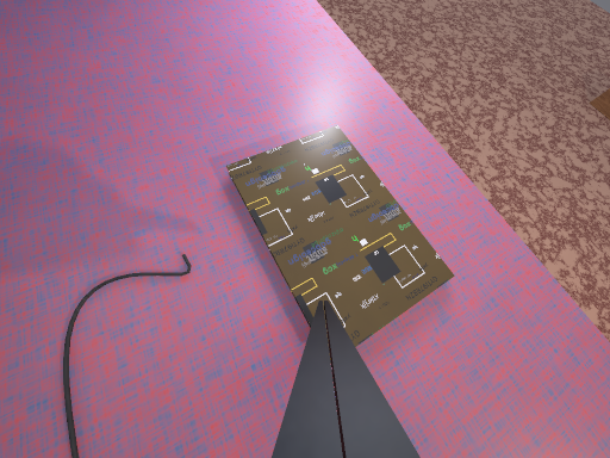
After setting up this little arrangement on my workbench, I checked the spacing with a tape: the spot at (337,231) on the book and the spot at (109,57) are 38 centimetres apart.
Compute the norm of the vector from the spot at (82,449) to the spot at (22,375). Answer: roughly 7.2 centimetres
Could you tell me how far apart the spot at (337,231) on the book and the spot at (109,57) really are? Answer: 38 centimetres
